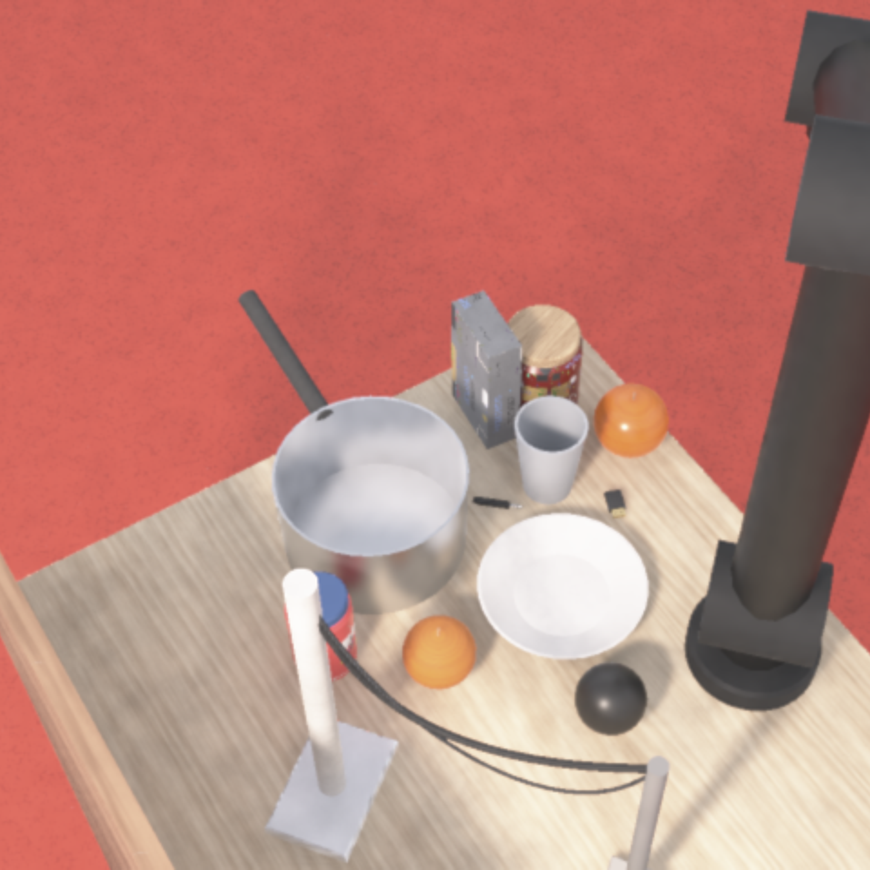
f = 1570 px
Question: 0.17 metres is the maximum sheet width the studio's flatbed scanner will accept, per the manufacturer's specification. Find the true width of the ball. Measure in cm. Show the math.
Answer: Distance from the camera ≈ 150.1 cm
Edges: (575, 698), (646, 698)
Size in the image = 646 - 575 = 71 px
Actual size = distance from the camera · size in the image / focal length = 150.1 · 71 / 1570 = 6.8 cm
